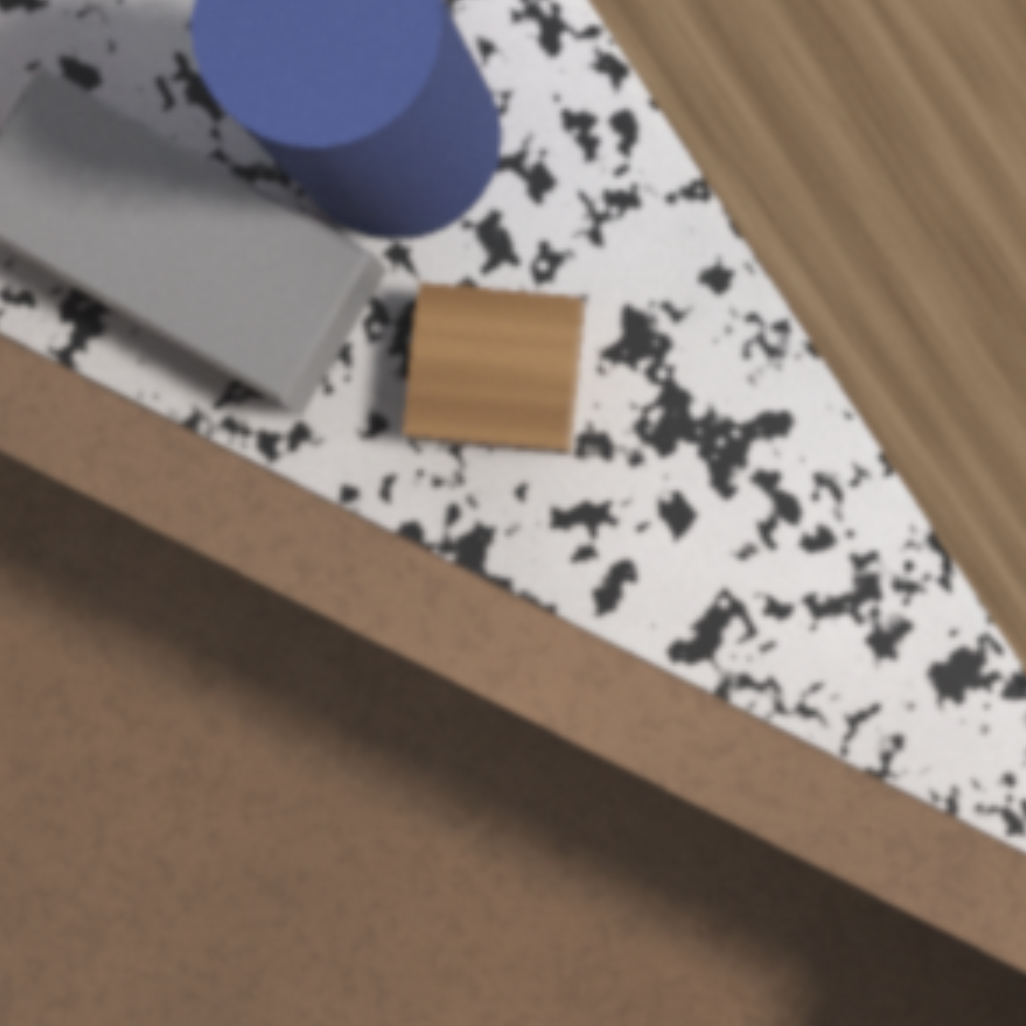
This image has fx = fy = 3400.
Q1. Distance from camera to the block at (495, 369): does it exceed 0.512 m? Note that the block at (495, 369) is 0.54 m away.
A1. yes

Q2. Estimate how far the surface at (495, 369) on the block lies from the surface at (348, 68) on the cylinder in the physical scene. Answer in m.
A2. ~0.085 m

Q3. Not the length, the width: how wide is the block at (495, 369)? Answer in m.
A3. ~0.026 m

